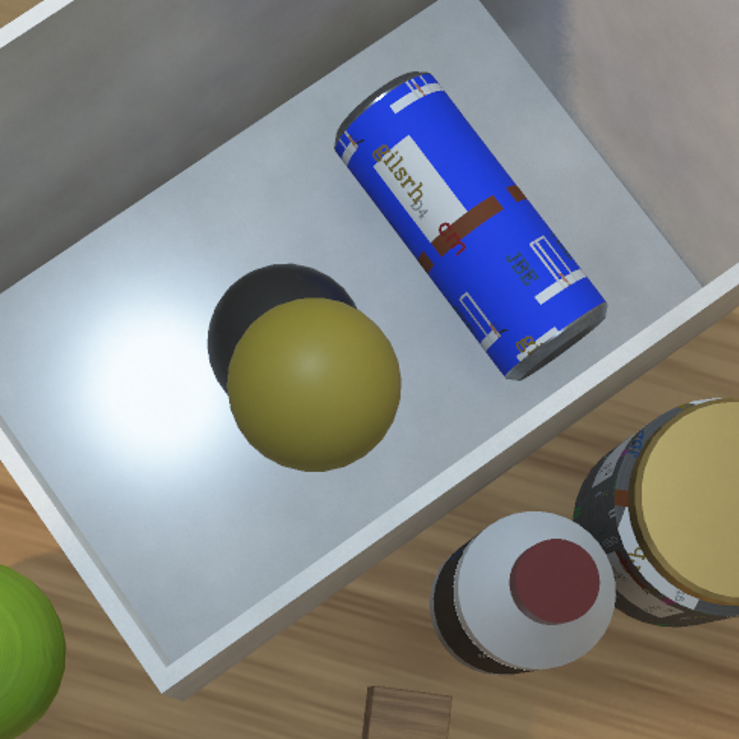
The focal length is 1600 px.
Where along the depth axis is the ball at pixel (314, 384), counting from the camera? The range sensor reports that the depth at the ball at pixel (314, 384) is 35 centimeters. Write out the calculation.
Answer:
Depth = 35.0 cm (your figure)
So the depth is 35.0 cm.
